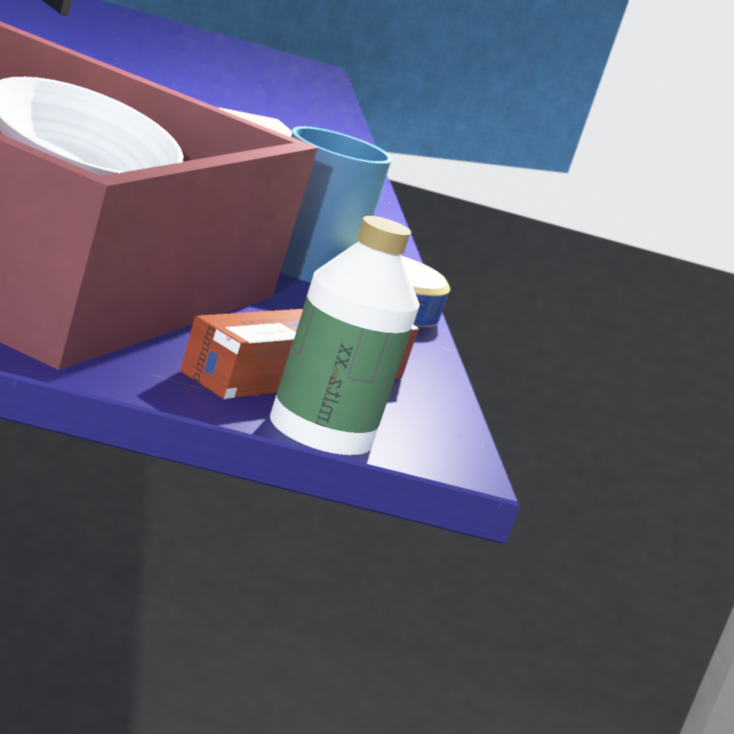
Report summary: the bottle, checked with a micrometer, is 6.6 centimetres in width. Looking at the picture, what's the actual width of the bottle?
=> 6.6 centimetres.
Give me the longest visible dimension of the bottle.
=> Approx. 14.5 centimetres.
